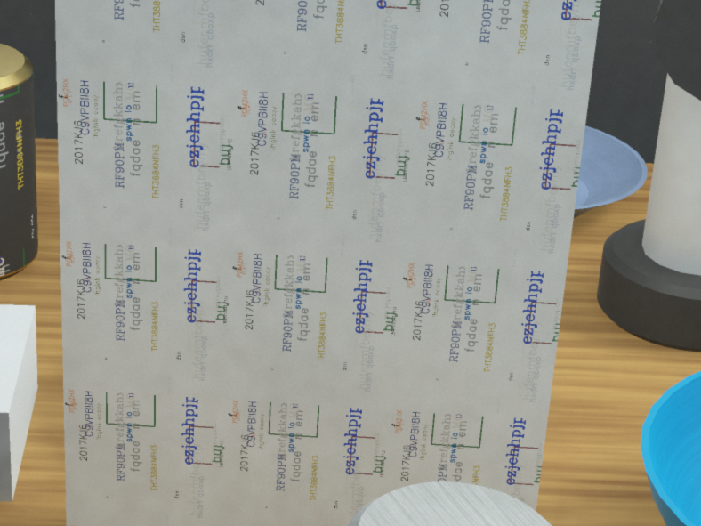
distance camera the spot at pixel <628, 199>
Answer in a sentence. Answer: The depth is 1.049 metres.
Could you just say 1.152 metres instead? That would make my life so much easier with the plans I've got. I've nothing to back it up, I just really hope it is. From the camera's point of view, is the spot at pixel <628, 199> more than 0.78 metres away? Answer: yep
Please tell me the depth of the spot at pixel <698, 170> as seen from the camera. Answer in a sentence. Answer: The spot at pixel <698, 170> sits about 0.858 metres away.
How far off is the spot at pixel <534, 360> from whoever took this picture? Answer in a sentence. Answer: The camera is 0.63 metres from the spot at pixel <534, 360>.
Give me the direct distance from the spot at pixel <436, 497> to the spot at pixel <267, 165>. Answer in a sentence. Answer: I get 0.136 metres.
